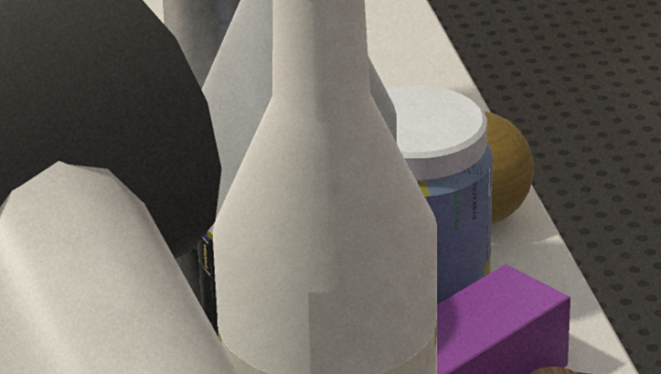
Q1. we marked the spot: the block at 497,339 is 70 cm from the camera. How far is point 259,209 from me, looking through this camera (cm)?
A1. 53 cm

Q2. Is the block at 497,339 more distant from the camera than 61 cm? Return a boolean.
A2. true

